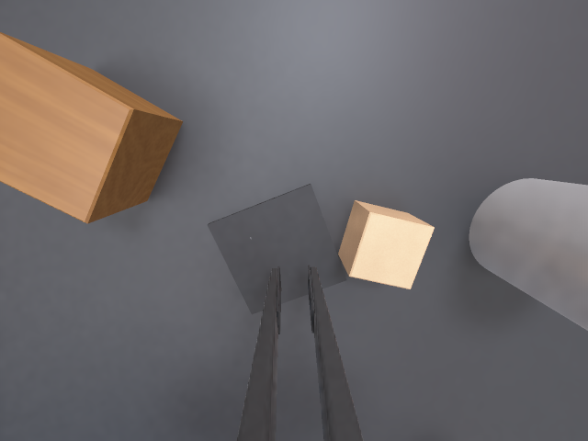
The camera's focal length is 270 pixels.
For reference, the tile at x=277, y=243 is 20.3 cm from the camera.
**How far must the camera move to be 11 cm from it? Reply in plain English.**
That comes to 9.3 cm.

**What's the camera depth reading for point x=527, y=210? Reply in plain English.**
Point x=527, y=210 has a depth from the camera of 16.6 cm.

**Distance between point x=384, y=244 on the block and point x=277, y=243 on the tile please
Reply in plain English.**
The direct distance between point x=384, y=244 on the block and point x=277, y=243 on the tile works out to 7.8 cm.

